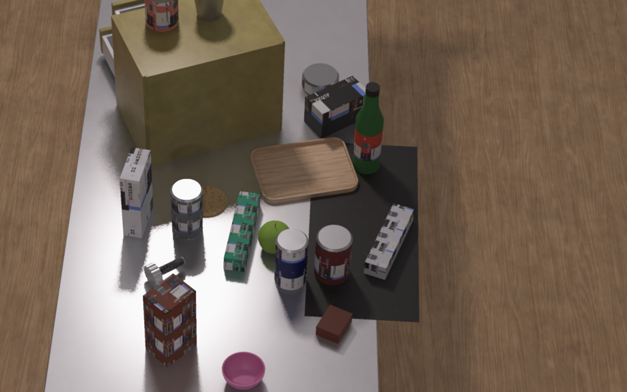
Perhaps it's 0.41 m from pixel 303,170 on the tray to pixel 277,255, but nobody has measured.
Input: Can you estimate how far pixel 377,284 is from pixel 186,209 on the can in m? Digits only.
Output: 0.42
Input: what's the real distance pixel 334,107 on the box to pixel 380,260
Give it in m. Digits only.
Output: 0.43
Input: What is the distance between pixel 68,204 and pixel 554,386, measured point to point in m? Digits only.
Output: 1.39
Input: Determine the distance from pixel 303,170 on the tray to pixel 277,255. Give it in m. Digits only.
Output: 0.35
